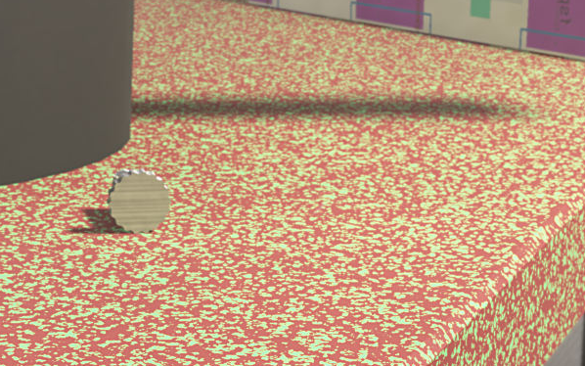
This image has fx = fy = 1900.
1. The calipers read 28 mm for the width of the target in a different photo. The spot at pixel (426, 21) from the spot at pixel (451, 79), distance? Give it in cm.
10.2 cm
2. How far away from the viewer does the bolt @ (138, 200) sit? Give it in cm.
36 cm
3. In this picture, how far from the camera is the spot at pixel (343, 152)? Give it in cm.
44.7 cm
